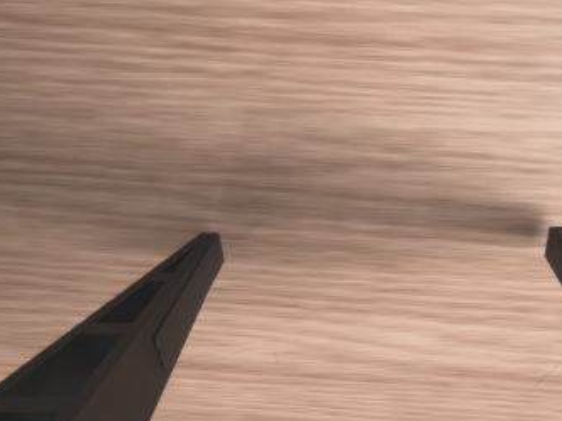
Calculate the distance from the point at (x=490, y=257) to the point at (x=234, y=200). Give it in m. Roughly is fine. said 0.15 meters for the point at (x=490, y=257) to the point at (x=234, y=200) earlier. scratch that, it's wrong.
Approximately 0.07 meters.
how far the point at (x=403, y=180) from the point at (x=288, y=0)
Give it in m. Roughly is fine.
Approximately 0.05 meters.
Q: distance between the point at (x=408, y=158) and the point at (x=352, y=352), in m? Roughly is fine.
Approximately 0.06 meters.
